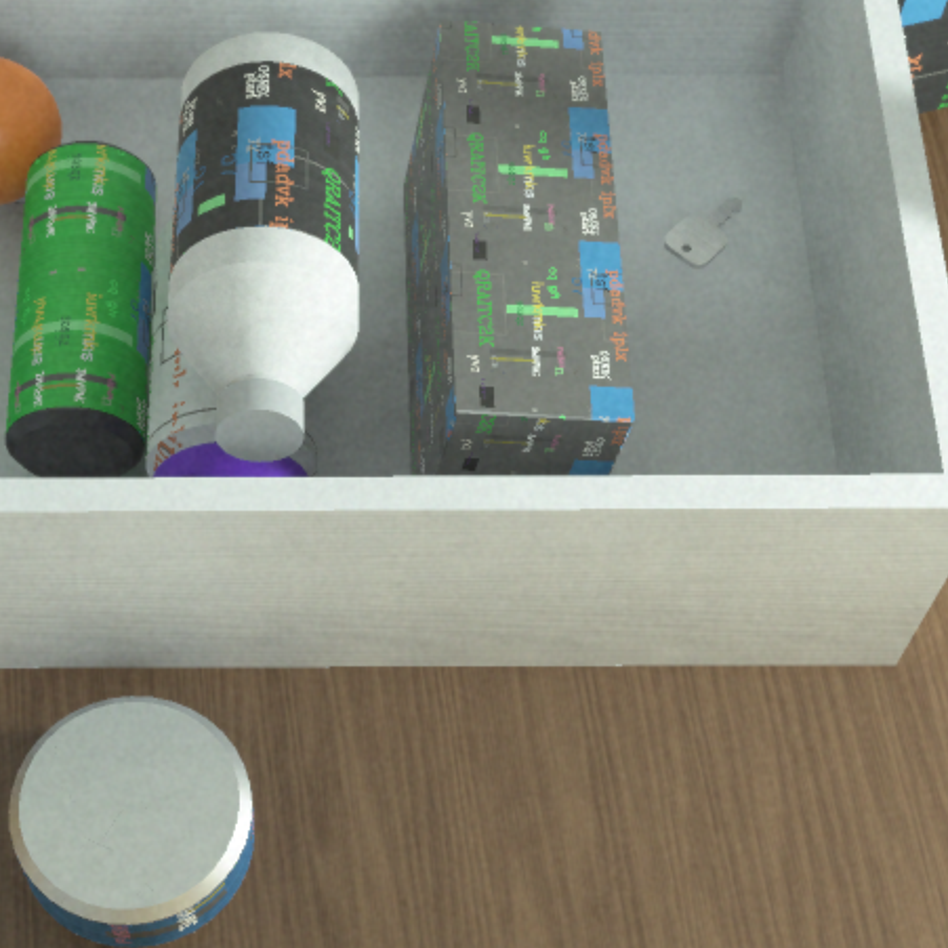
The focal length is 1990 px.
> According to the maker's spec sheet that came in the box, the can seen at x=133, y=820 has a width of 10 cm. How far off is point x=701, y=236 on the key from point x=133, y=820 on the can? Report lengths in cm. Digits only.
43
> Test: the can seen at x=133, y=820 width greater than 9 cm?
Yes.
